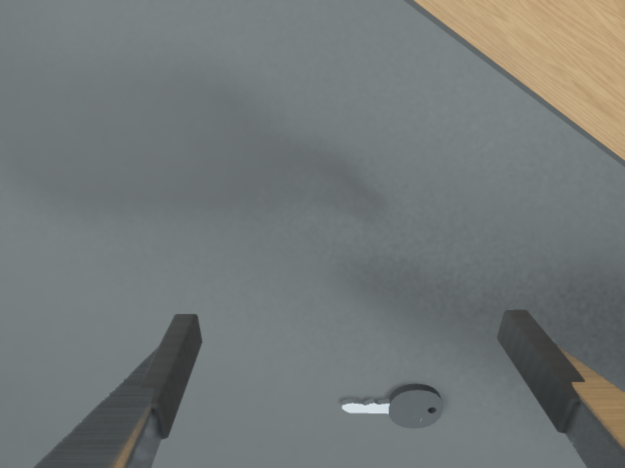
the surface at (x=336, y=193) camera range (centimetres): 13.6
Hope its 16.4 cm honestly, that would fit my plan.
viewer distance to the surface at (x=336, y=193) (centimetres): 13.6
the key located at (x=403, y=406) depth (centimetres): 17.5
